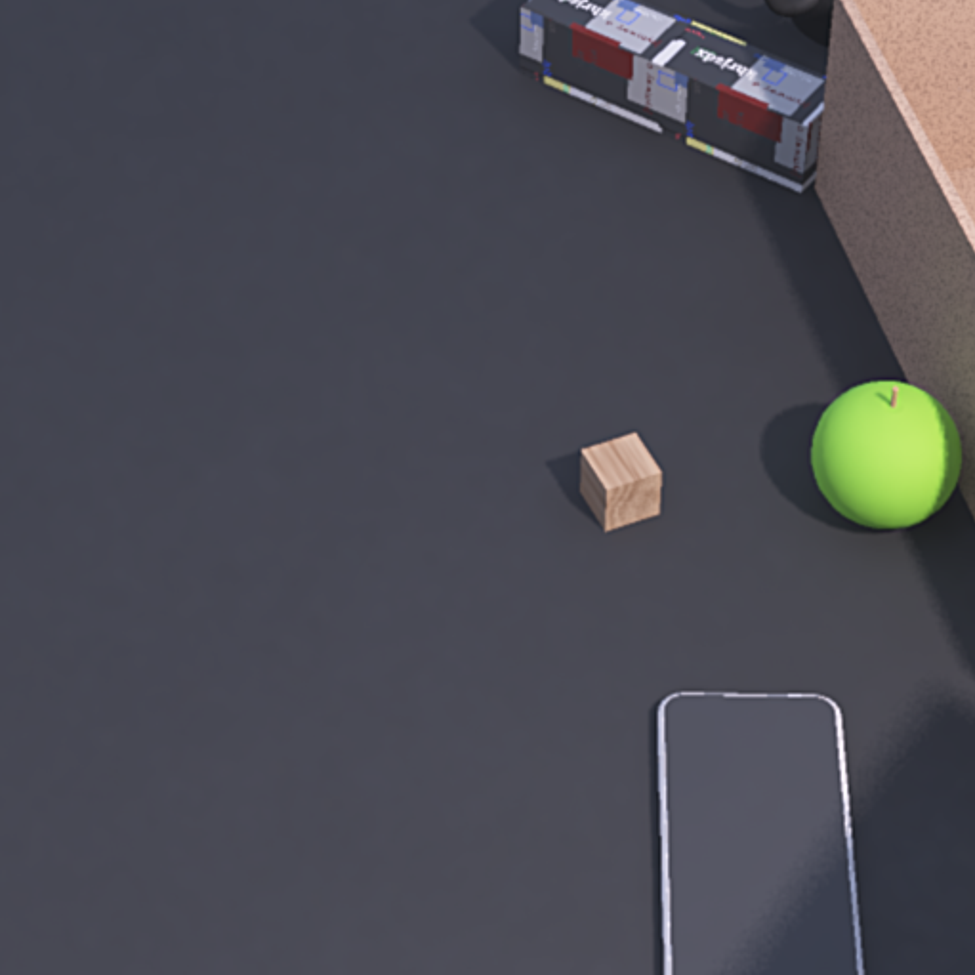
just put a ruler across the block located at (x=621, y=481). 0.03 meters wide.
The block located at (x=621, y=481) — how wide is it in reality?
0.03 meters
